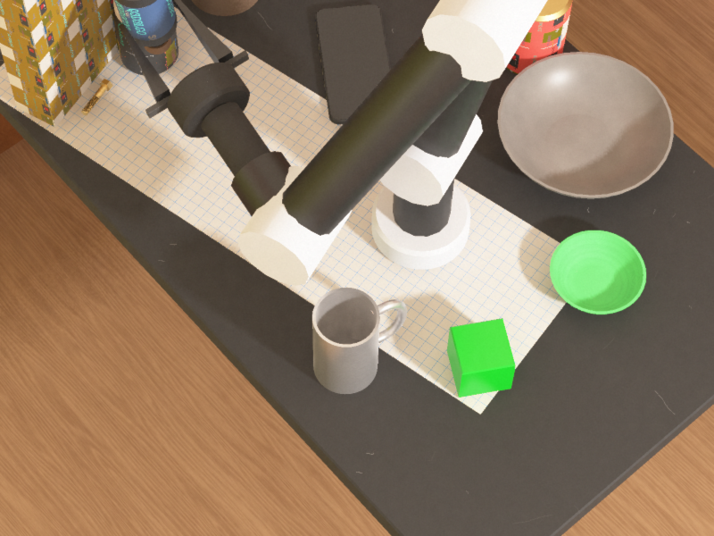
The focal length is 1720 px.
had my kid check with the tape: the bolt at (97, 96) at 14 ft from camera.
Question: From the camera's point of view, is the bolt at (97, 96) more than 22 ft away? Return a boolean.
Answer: false

